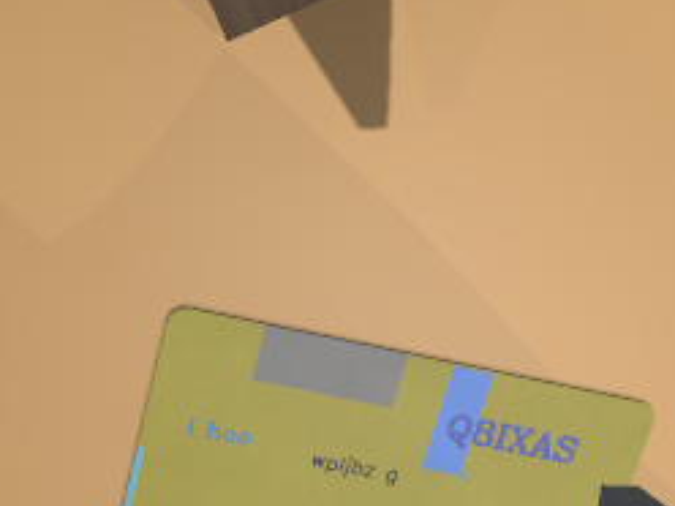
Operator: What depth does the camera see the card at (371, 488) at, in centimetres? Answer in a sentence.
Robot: Along the camera's viewing axis, the card at (371, 488) is 20 cm out.
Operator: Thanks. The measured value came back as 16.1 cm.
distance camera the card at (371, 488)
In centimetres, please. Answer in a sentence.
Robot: Along the camera's viewing axis, the card at (371, 488) is 16.1 cm out.
